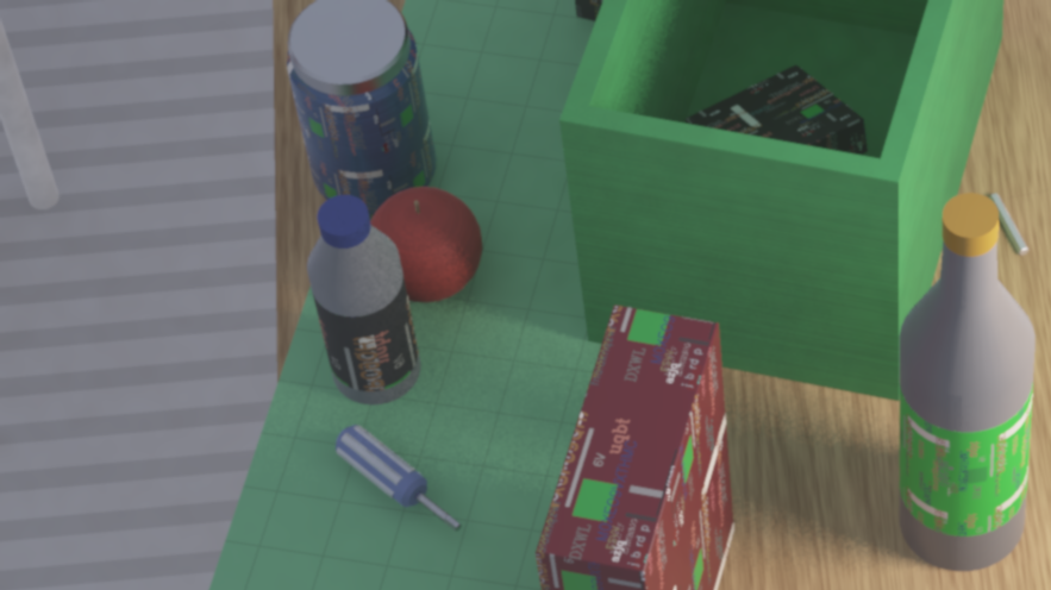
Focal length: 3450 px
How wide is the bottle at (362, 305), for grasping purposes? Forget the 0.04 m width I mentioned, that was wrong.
0.05 m.

